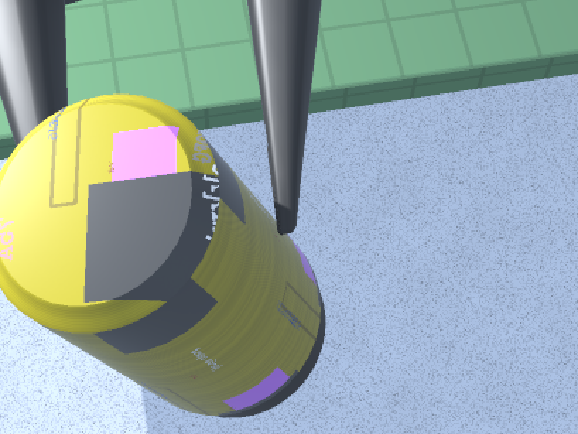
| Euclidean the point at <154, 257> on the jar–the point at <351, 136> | 132 cm |
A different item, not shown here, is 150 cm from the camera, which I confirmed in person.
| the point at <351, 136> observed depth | 167.5 cm |
